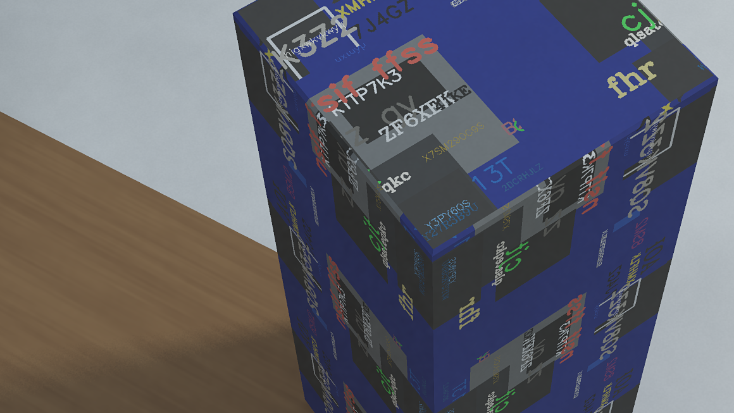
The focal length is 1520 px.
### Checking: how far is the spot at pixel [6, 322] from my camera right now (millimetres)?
roughly 502 millimeters

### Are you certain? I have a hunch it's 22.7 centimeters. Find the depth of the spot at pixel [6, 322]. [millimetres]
roughly 502 millimeters

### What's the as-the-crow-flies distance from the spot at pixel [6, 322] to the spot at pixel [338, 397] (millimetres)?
roughly 131 millimeters

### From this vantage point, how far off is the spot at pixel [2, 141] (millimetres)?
roughly 540 millimeters

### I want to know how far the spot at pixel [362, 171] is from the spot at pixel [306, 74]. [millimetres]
roughly 26 millimeters

